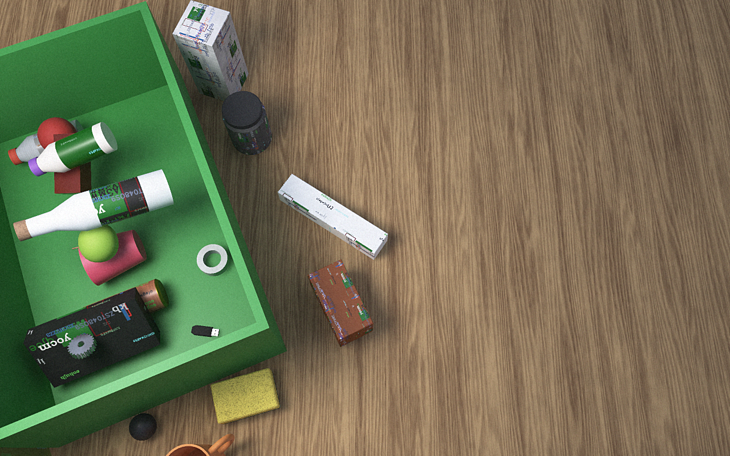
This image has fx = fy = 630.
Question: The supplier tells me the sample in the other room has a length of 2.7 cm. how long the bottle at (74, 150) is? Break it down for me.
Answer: Distance from the camera ~ 102.8 cm
Edges: (31, 169), (112, 134)
Size in the image = sqrt((112 - 31)**2 + (169 - 134)**2) = 88 px
Actual size = distance from the camera * size in the image / focal length = 102.8 * 88 / 630 = 14.4 cm
